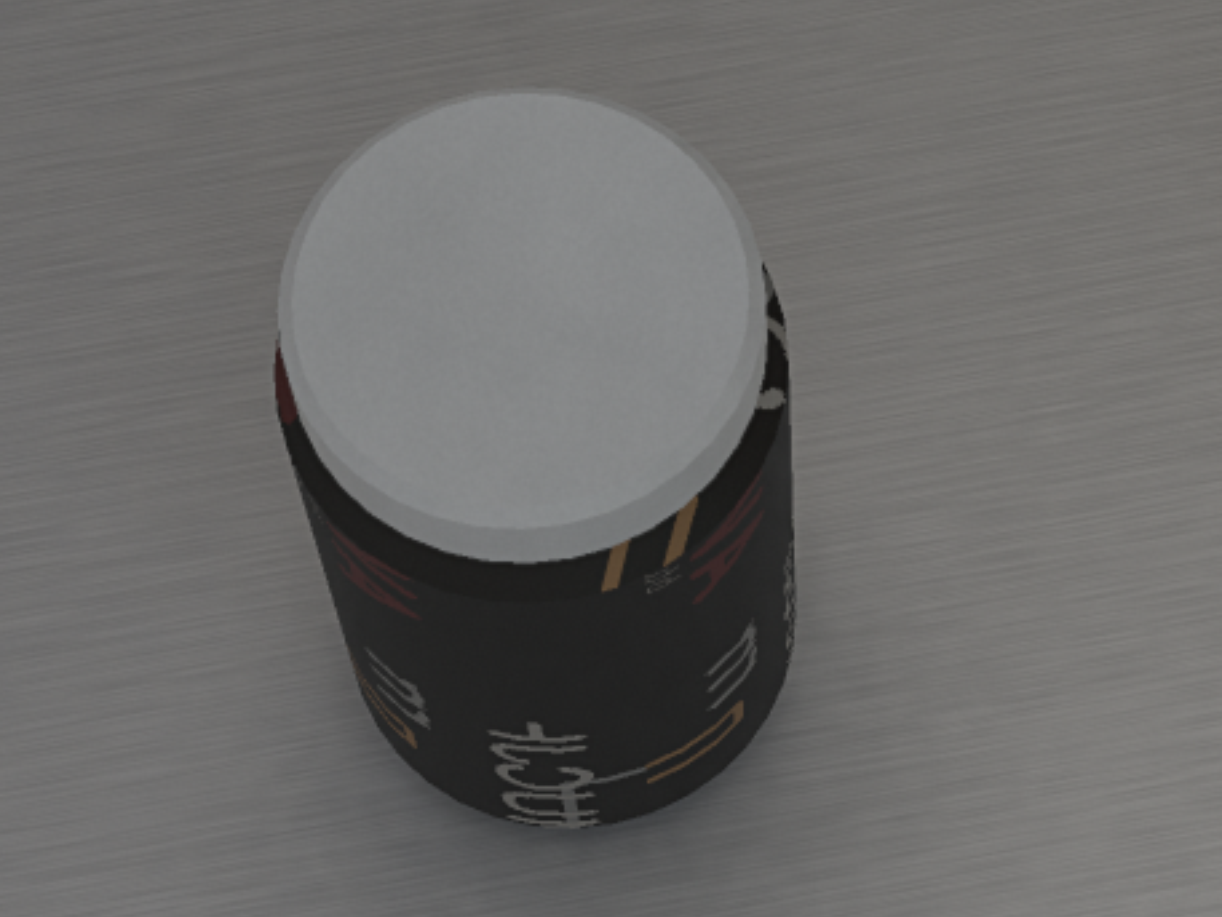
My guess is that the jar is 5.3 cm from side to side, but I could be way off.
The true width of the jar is 6.4 cm.
